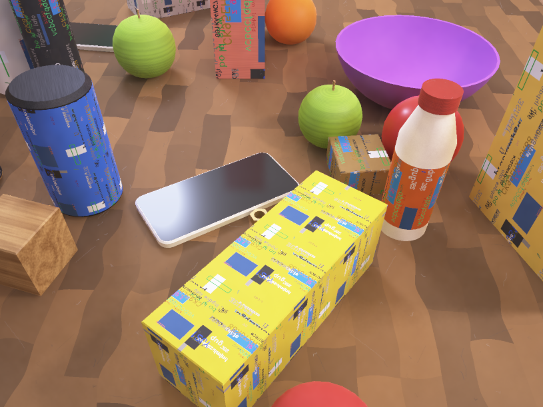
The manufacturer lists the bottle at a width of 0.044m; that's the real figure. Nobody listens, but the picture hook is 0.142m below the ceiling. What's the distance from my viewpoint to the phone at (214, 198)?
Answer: The depth is 0.455m.
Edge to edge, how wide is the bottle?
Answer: 0.044m
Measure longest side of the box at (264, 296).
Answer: It's 0.199m long.
